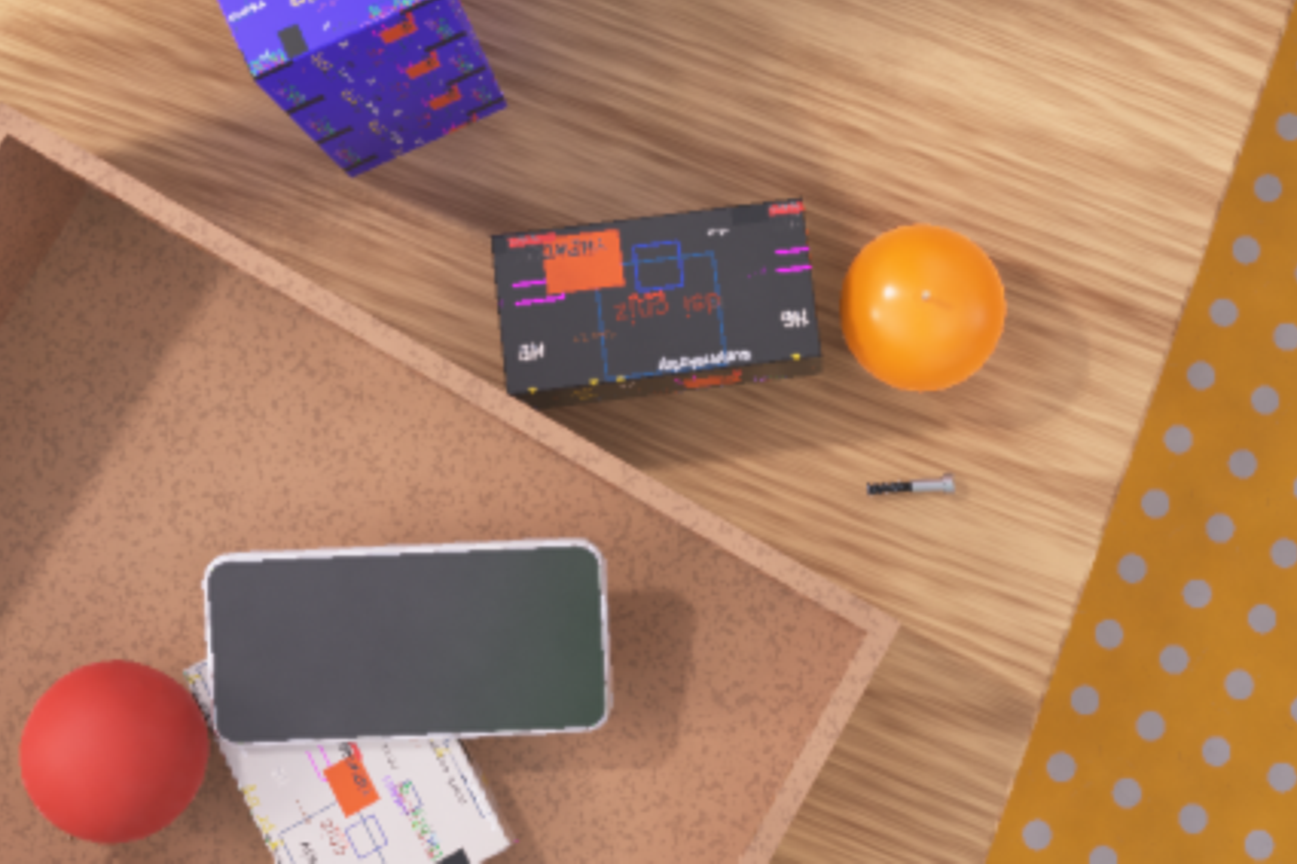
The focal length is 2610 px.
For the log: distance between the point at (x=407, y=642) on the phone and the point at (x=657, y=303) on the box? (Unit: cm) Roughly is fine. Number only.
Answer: 17
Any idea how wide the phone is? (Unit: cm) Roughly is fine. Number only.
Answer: 8
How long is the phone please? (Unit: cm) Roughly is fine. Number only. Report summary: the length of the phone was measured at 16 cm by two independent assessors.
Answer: 16
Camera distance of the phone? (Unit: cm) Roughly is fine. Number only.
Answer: 104
